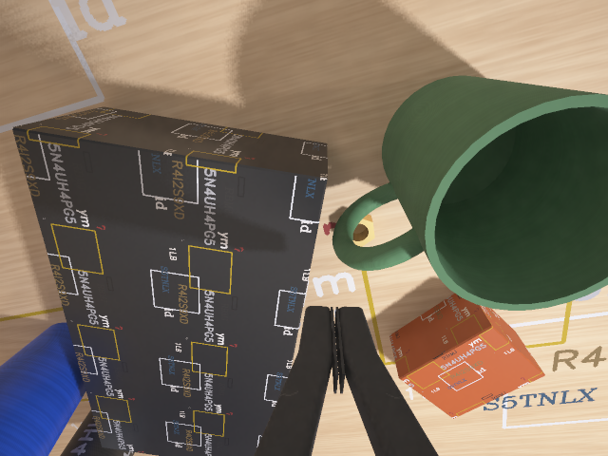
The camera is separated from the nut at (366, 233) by 20.4 cm.
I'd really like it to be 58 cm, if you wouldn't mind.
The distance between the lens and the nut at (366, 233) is 20.4 cm.
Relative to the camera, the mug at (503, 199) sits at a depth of 16.9 cm.
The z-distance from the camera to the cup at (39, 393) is 21.6 cm.
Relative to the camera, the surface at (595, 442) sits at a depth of 29.9 cm.
